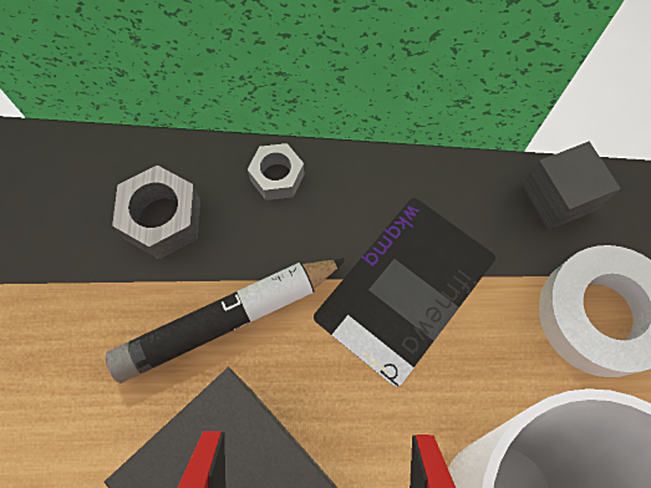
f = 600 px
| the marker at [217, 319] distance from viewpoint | 28 centimetres |
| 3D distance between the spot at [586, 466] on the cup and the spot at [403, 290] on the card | 11 centimetres |
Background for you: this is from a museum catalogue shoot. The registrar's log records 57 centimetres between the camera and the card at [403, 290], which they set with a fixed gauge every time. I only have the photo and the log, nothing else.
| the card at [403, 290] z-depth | 57 centimetres |
